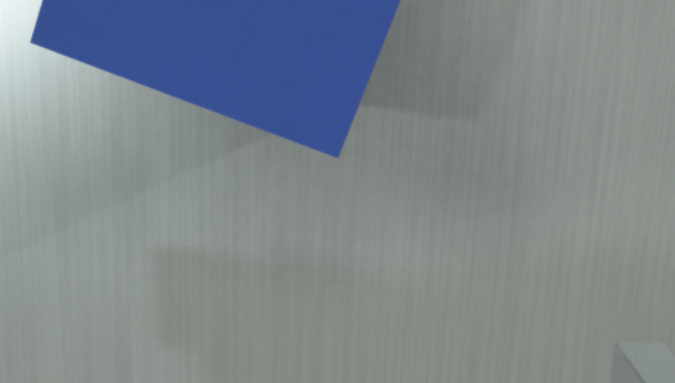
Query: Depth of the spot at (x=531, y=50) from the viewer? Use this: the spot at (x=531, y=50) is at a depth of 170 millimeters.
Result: 170 millimeters
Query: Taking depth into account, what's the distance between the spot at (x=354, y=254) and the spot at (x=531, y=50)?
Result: approx. 54 millimeters
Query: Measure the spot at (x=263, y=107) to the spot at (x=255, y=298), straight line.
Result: approx. 70 millimeters
